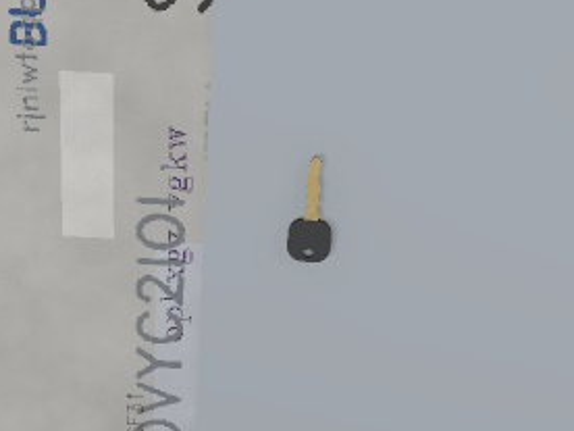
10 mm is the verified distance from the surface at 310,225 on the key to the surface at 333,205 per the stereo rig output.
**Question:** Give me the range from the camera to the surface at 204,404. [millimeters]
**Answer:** 374

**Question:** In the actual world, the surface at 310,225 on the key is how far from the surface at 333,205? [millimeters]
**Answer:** 10

